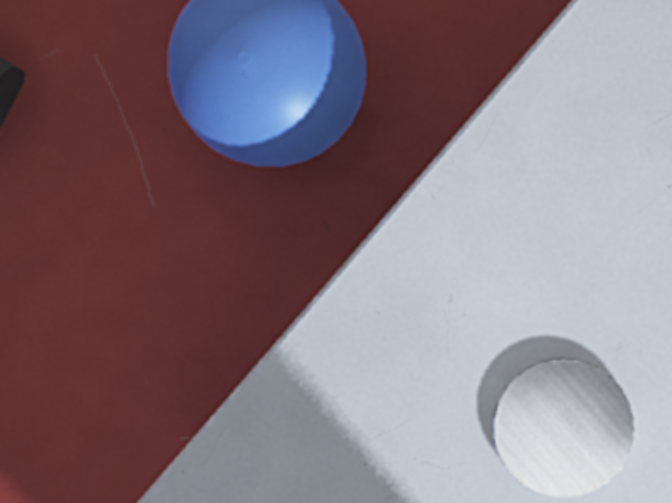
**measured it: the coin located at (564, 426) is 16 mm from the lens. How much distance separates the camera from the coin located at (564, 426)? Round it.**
I think there's been a mix-up: it looks like 16cm, not 16 mm.

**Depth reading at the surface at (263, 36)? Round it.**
About 16cm.

